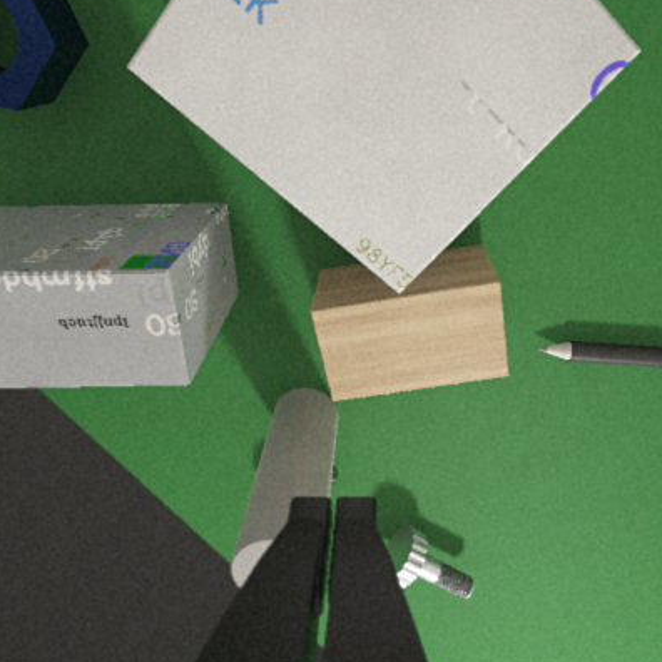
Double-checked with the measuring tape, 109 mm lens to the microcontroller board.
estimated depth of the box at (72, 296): 153 mm
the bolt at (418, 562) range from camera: 245 mm
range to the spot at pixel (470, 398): 231 mm
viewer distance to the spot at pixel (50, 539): 1529 mm
